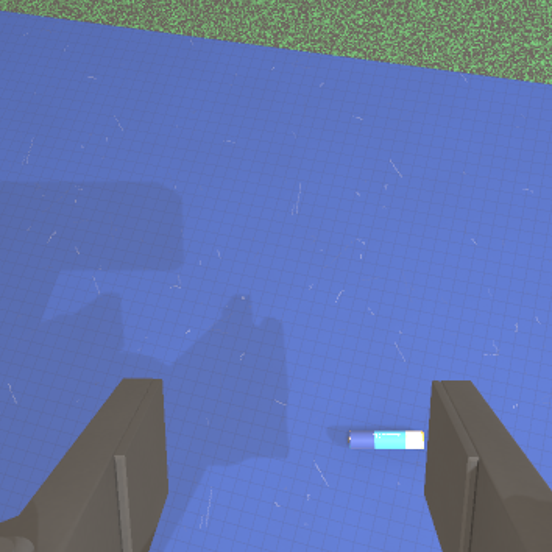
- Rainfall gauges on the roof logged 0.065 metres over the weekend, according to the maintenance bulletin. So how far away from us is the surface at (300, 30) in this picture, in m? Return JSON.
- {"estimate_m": 1.531}
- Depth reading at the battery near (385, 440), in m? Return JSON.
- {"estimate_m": 0.393}
